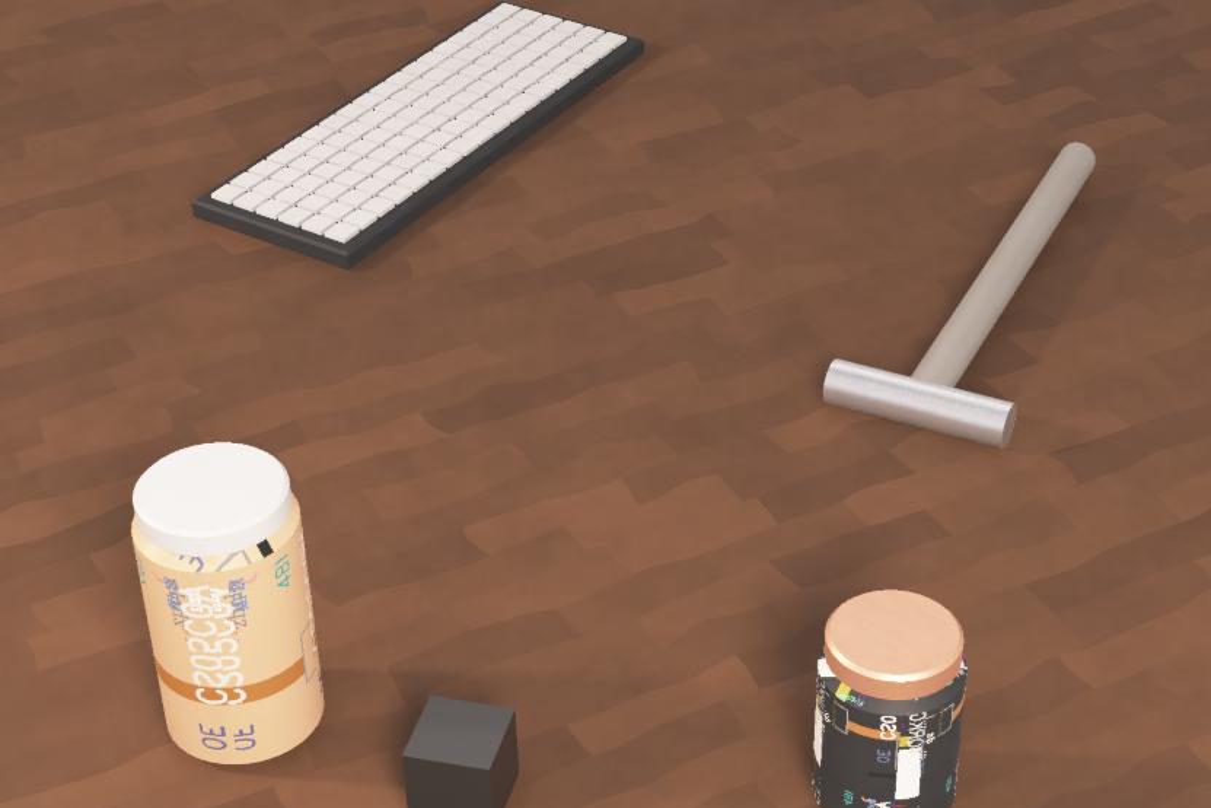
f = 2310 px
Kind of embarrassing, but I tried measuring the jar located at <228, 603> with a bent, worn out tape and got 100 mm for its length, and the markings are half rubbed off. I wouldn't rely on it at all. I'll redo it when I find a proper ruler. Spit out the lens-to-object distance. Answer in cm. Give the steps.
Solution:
Real size ≈ 15.6 cm
Opposite edges: (201, 445), (259, 760)
Size in the image = √((259 - 201)² + (760 - 445)²) = 320 px
Depth = focal length × real size / size in the image = 2310 × 15.6 / 320 = 112.6 cm
